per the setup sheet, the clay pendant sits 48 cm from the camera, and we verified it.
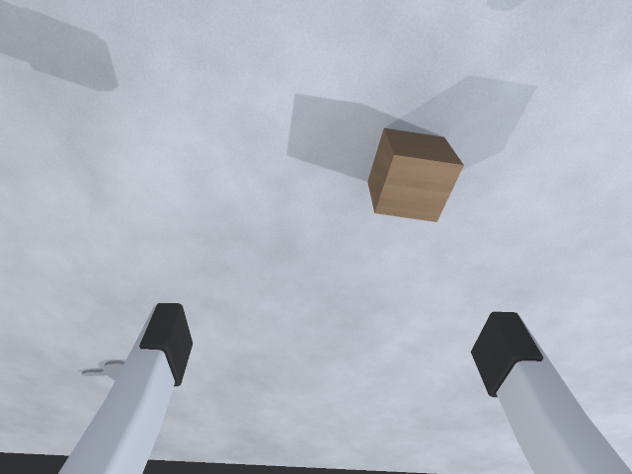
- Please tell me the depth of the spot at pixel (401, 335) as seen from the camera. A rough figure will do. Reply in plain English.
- In camera coordinates, the spot at pixel (401, 335) has a depth of 27 cm.
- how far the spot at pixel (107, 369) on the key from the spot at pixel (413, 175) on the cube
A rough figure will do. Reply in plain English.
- Measured point to point, the spot at pixel (107, 369) on the key and the spot at pixel (413, 175) on the cube are 30 cm apart.
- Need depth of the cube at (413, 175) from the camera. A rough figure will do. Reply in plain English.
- The cube at (413, 175) is at a depth of 15 cm.
